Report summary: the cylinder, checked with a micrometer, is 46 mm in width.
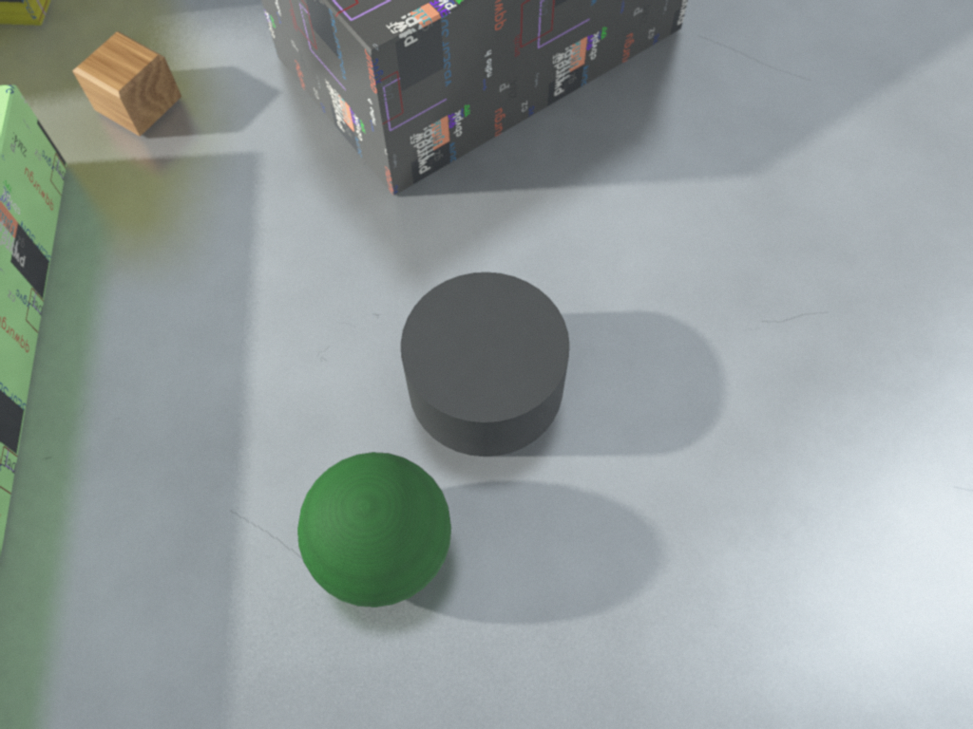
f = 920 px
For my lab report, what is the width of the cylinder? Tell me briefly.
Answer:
46 mm wide.
